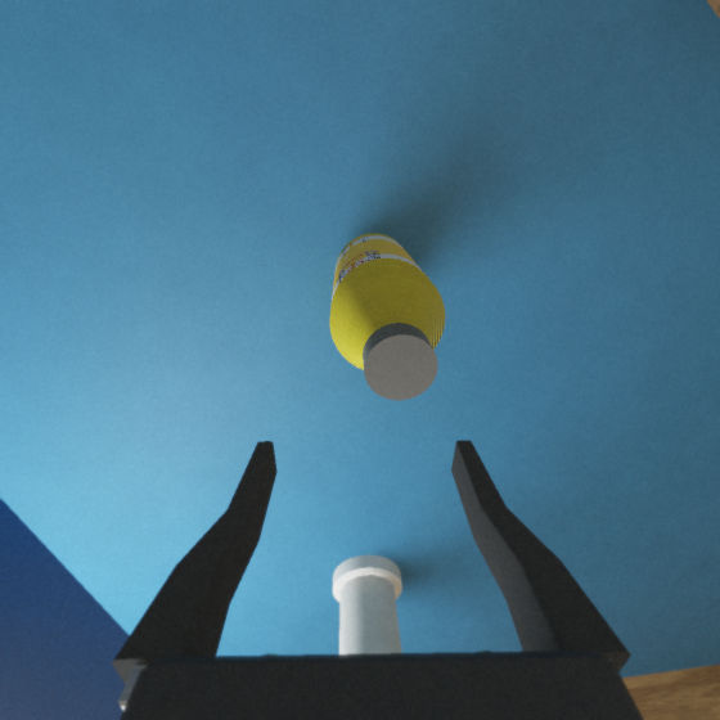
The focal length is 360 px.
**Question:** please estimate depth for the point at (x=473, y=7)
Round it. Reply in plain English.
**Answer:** Estimated at 22 cm.

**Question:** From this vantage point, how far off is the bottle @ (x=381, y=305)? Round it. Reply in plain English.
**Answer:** I'd estimate 16 cm.

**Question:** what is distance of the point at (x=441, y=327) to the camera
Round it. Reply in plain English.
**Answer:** The camera is 19 cm from the point at (x=441, y=327).

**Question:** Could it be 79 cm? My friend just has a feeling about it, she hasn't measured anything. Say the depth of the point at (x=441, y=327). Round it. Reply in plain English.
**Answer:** Maybe 19 cm.

